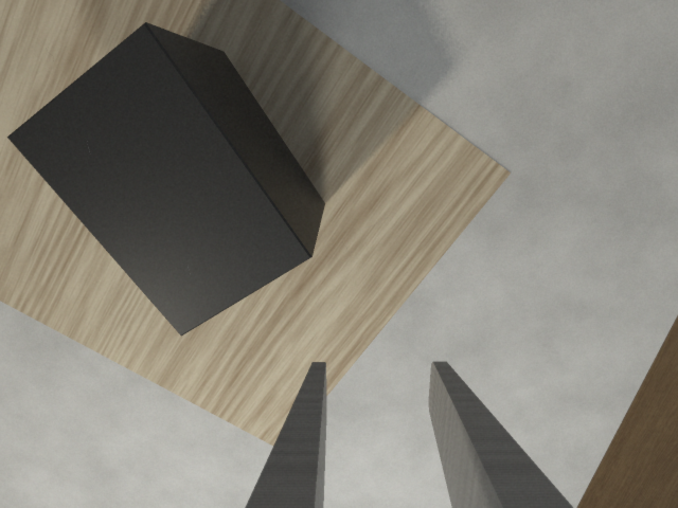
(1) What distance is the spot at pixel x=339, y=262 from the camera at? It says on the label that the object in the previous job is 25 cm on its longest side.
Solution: 28.3 cm
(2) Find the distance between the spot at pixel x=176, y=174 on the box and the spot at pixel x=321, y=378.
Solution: 10.6 cm
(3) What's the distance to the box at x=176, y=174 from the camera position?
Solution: 16.6 cm
